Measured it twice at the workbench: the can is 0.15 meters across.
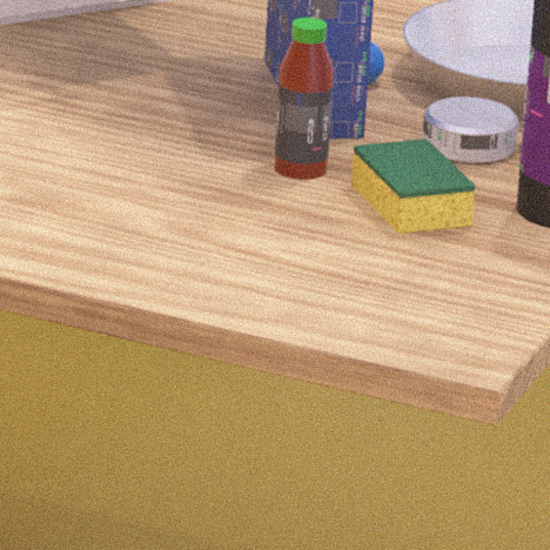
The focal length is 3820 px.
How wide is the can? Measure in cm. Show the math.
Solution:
Physical size ≈ 15.0 cm (given)
No estimate is needed, so the answer is 15.0 cm.
